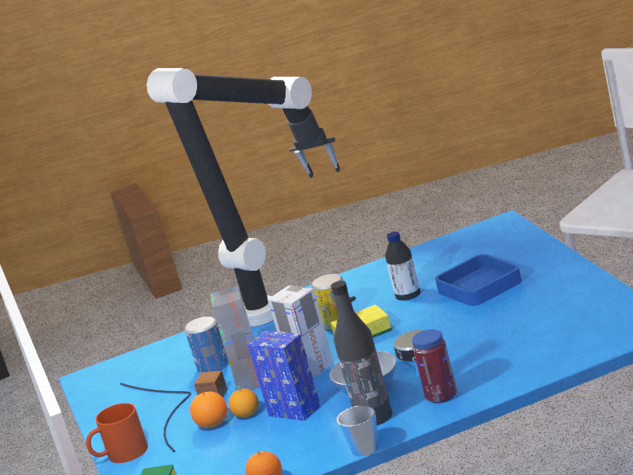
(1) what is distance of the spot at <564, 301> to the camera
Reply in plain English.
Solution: Depth: 3.45 m.
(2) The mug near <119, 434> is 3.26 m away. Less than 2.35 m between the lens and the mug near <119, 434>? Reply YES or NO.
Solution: NO
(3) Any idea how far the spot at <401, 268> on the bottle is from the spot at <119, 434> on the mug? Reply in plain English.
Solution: 0.78 m
